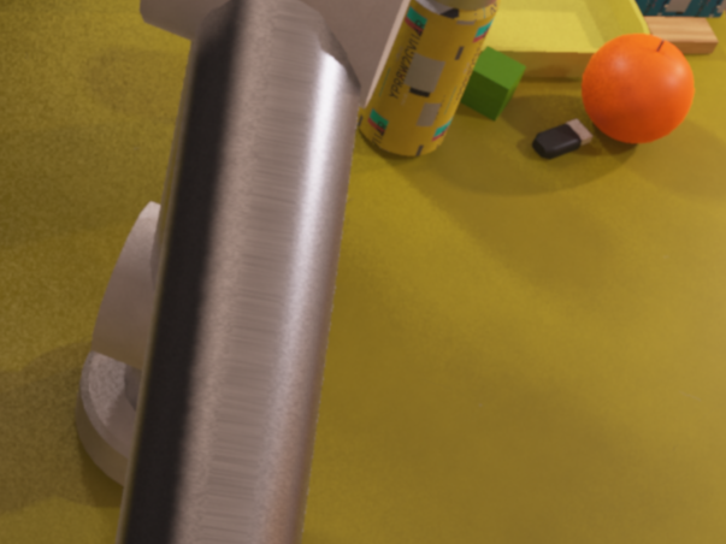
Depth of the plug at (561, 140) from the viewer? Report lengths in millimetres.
1140

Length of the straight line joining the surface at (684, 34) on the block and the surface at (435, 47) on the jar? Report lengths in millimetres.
322

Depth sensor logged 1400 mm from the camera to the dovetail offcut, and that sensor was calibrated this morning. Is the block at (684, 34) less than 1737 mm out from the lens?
Yes

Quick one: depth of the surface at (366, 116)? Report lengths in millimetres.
1091

